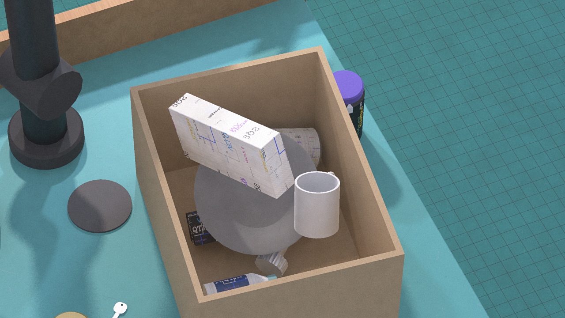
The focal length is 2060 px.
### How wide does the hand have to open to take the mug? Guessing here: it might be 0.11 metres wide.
0.07 metres

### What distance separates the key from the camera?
3.1 metres

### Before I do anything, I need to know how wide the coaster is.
0.1 metres

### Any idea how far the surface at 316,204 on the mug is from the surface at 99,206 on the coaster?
0.39 metres

